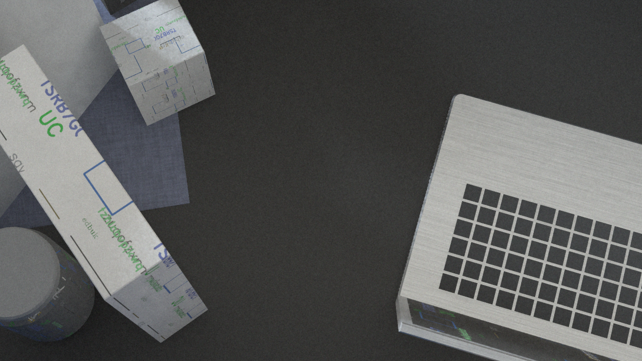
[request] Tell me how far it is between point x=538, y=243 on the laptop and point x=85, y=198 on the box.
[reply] 46.8 cm.
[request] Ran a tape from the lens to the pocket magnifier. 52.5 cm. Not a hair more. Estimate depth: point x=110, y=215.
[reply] 70.3 cm.
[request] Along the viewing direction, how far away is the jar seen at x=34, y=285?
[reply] 82.1 cm.
